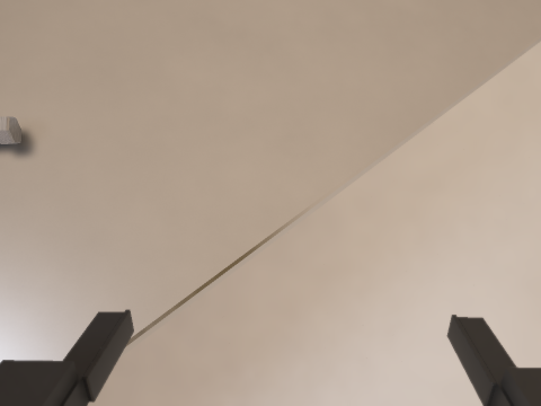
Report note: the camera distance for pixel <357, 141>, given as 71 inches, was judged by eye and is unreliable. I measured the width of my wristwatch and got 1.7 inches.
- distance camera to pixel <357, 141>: 10.5 inches
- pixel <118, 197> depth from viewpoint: 9.2 inches
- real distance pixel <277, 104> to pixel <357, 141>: 2.5 inches
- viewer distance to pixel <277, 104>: 10.6 inches
